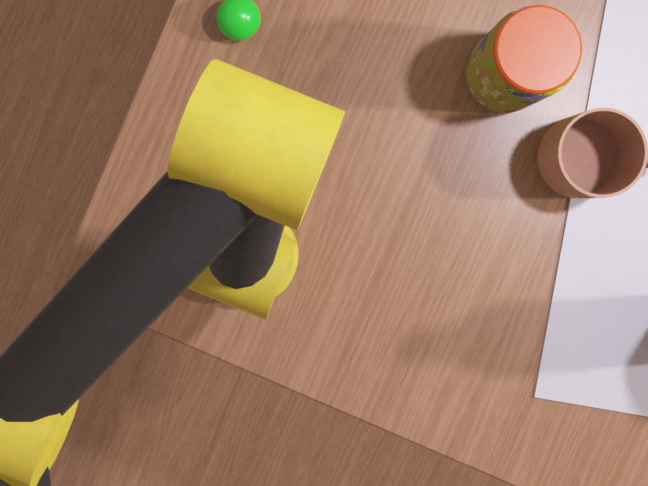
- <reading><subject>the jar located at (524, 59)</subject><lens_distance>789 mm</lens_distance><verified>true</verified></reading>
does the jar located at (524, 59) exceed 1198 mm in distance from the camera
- no
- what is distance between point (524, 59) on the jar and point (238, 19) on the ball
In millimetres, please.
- around 277 mm
